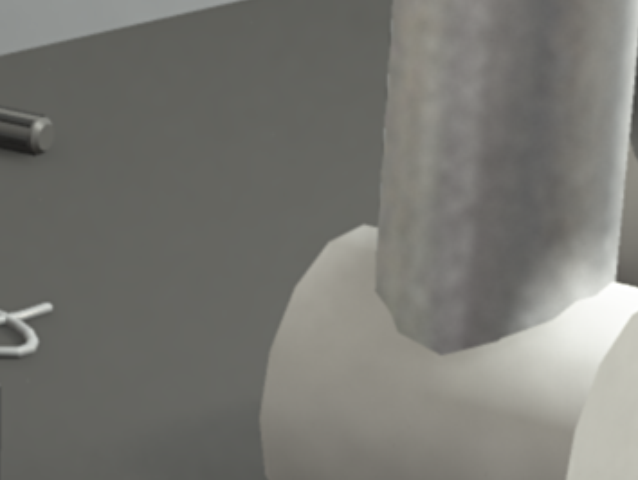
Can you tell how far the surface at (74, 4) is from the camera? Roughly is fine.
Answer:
377 cm
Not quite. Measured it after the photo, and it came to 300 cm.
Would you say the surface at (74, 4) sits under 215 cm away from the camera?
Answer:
No
